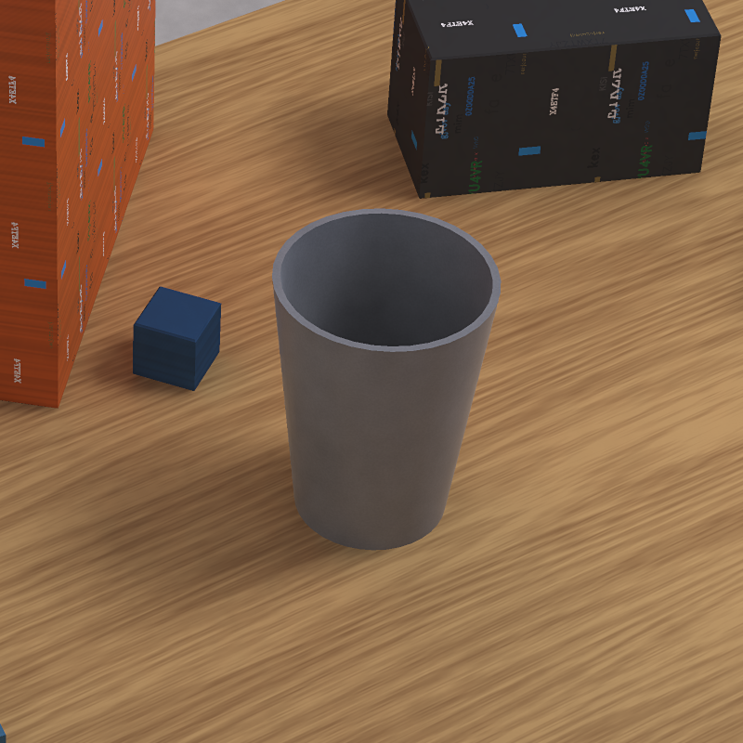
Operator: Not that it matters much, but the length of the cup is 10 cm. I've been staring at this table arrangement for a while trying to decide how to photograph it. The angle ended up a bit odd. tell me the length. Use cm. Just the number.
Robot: 10
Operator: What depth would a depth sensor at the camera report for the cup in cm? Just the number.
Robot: 92.8
